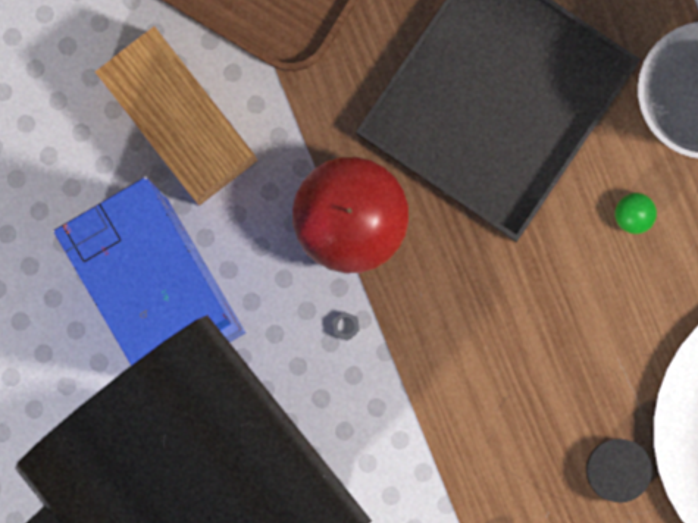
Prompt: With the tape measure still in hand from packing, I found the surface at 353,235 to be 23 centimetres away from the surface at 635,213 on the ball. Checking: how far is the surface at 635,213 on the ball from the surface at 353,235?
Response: 23 centimetres.

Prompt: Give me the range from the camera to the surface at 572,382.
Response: 223.5 centimetres.

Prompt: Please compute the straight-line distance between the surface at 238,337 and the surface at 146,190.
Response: 23.7 centimetres.

